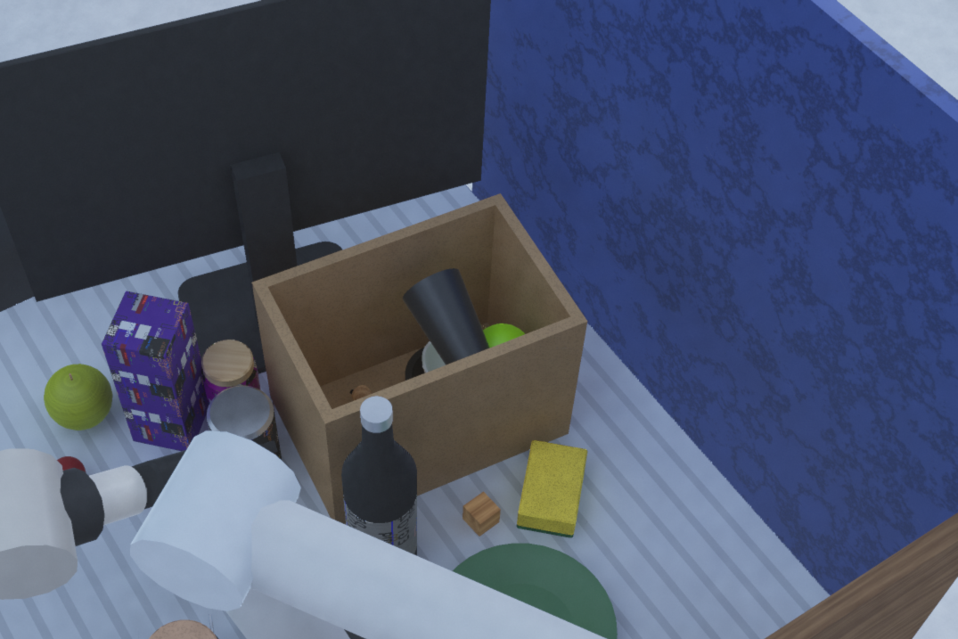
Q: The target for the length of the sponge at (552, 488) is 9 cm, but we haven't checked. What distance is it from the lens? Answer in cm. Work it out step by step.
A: Physical size: about 10.5 cm
Endpoints: (544, 532), (559, 444)
Size in the image = sqrt((559 - 544)^2 + (532 - 444)^2) = 89 px
Focal length: about 1350 px
Depth = focal length * physical size / size in the image = 1350 * 10.5 / 89 = 159.3 cm
